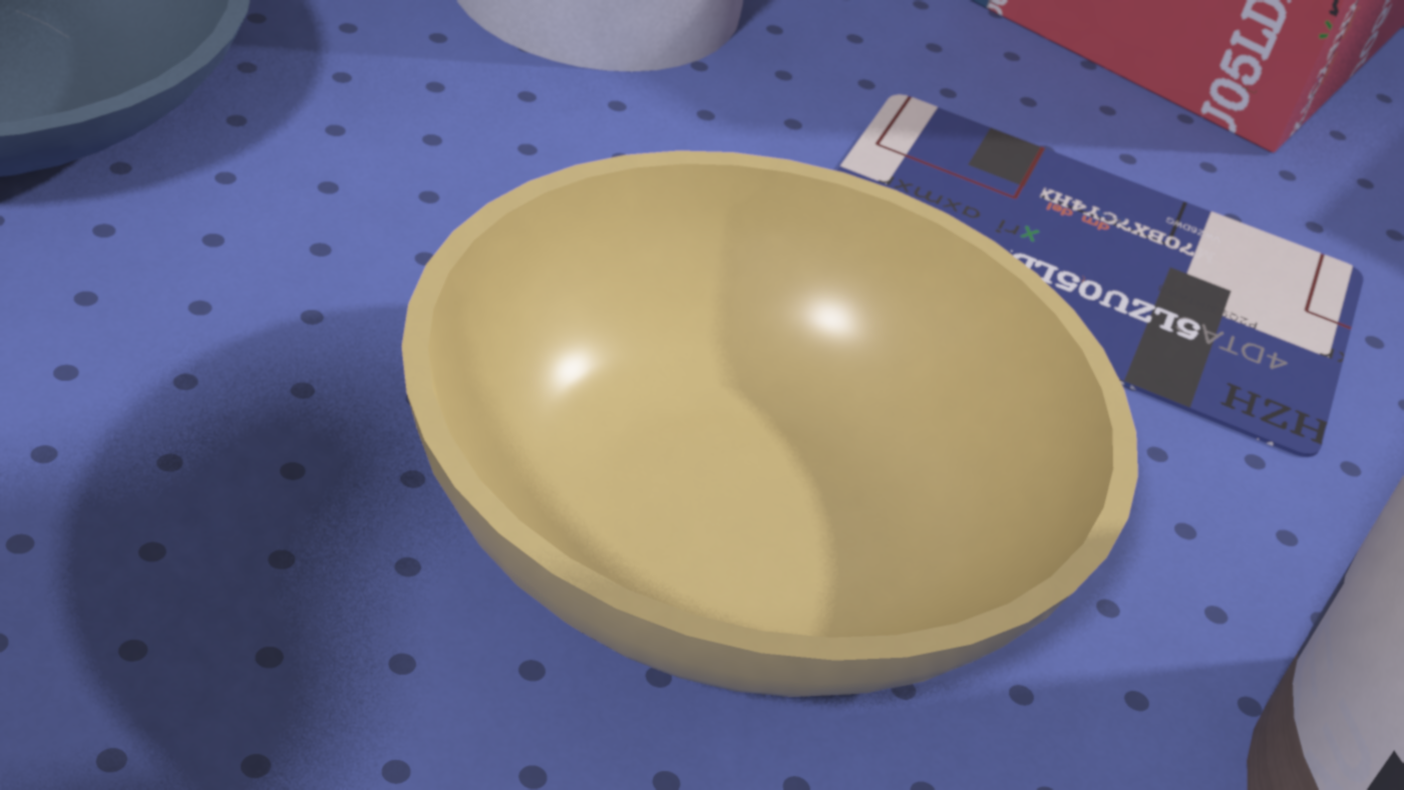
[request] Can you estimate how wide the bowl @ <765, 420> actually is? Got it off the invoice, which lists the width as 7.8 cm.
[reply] 7.8 cm.
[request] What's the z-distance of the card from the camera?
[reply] ~26.7 cm.
